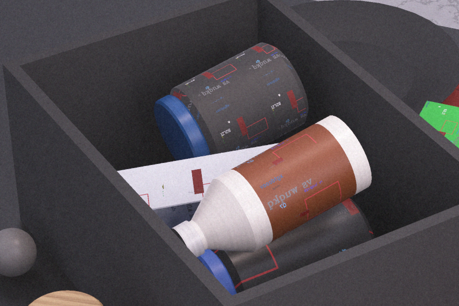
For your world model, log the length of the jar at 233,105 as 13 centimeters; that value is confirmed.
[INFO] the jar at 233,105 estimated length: 13 centimeters
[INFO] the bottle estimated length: 16 centimeters
